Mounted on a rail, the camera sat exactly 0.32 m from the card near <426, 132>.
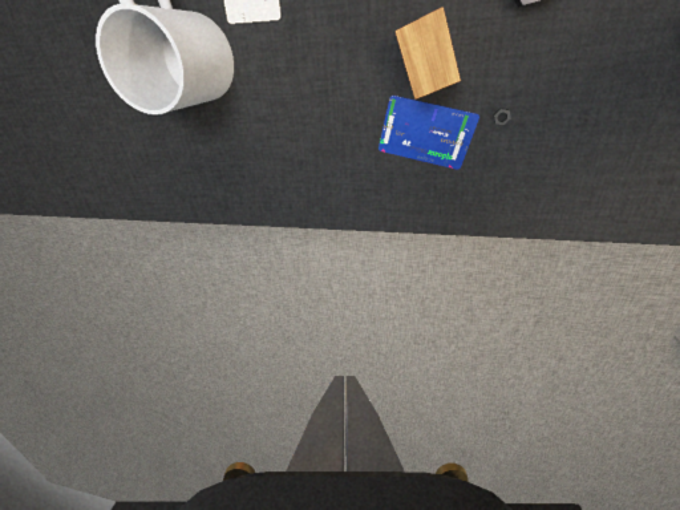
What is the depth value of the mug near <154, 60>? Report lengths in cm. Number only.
32.7

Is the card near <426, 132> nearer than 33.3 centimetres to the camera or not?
Yep

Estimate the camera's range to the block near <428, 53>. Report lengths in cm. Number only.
24.8

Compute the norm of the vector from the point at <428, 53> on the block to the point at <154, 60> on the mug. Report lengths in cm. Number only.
25.8

